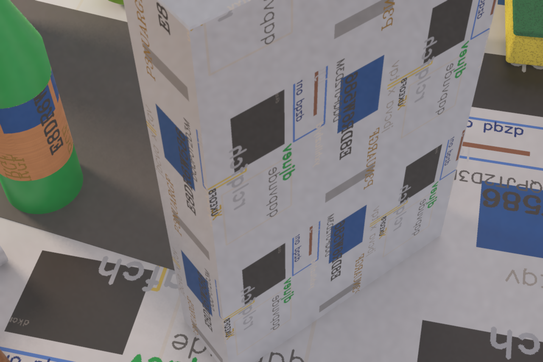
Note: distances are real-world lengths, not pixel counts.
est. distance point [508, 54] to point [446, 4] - 12.9 inches.
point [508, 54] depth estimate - 28.9 inches.
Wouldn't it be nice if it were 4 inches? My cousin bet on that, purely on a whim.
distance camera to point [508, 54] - 28.9 inches.
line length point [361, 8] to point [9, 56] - 9.9 inches.
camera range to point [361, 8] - 15.2 inches.
